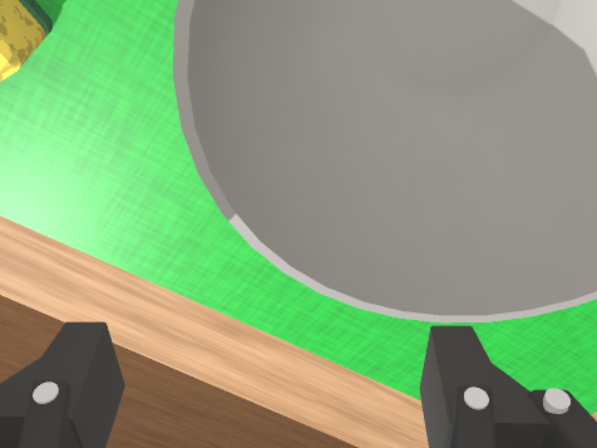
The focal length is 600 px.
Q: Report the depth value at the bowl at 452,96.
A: 18.7 cm.
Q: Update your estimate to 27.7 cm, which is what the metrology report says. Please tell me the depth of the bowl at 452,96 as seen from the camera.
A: 27.7 cm.
